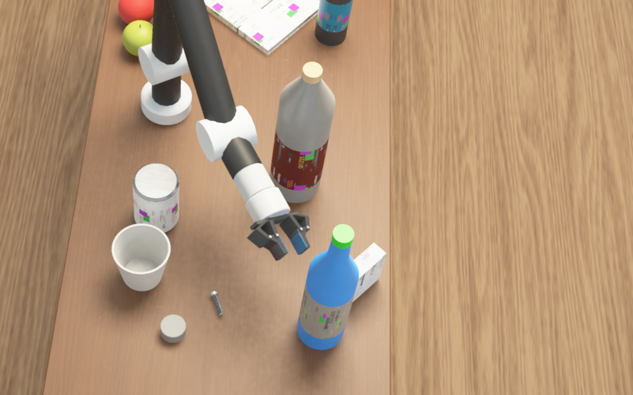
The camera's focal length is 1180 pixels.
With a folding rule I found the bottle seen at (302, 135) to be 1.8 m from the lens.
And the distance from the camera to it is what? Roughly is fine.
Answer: 1.8 m.
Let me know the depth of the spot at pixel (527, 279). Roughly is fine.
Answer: ~2.9 m.
